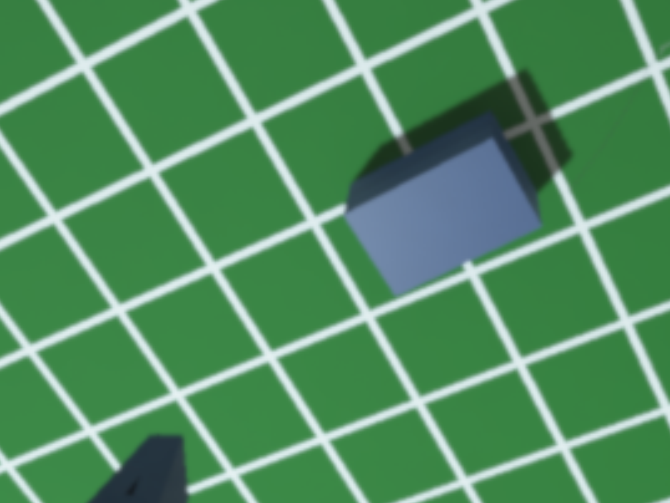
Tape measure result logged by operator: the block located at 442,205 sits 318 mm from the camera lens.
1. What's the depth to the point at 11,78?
The depth is 339 mm.
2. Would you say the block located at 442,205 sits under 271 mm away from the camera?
No.
